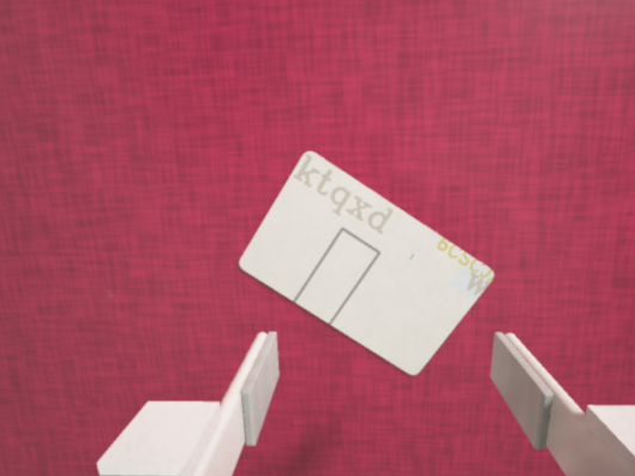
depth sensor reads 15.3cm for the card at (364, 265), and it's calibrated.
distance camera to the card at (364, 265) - 15.3cm.
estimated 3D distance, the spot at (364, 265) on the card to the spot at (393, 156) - 5cm.
